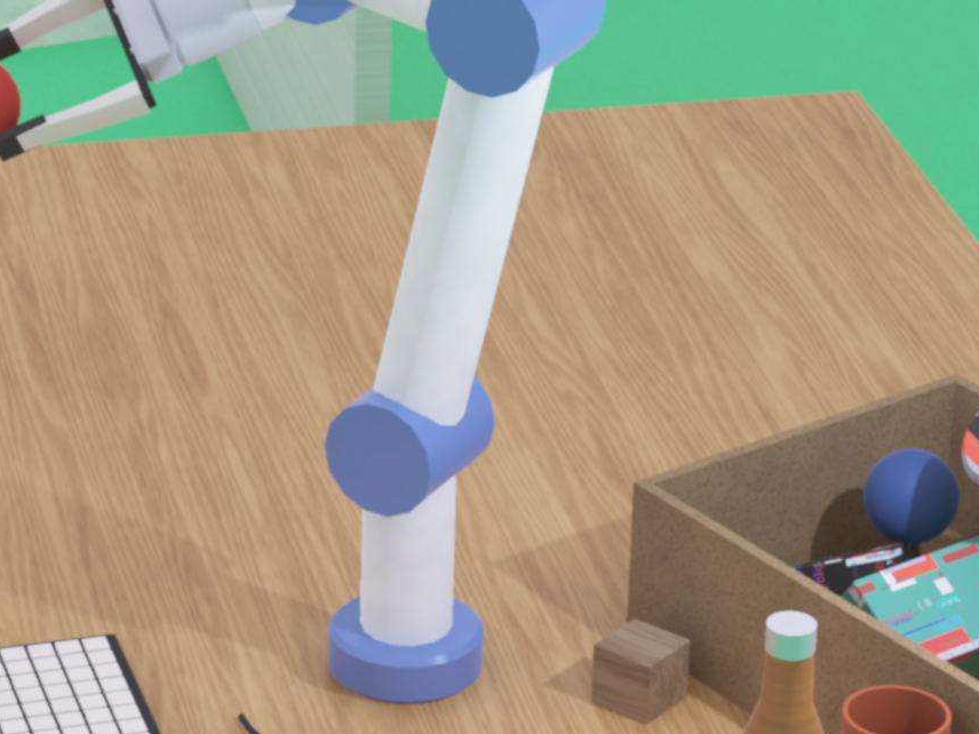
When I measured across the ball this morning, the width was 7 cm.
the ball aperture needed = 7 cm
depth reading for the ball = 325 cm
